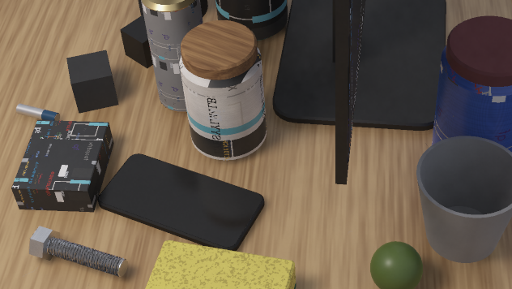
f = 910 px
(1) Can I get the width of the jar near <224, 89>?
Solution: 2.7 in.
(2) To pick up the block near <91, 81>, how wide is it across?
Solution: 1.6 in.
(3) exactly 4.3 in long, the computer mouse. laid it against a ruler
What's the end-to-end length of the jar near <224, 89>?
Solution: 5.1 in.
